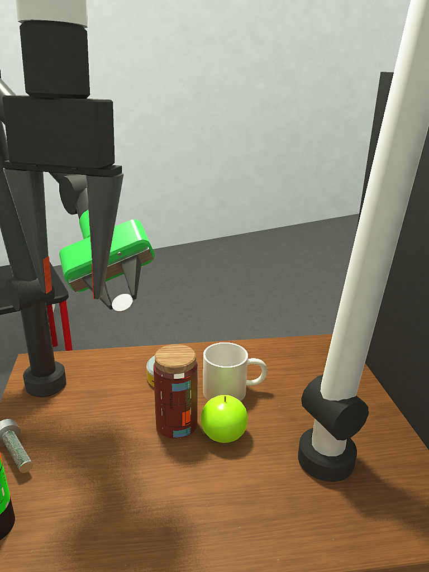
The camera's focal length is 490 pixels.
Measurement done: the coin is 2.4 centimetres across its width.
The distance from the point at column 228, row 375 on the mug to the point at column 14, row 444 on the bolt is 34.9 centimetres.
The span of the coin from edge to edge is 2.4 centimetres.
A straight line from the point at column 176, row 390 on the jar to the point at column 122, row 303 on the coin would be 22.7 centimetres long.
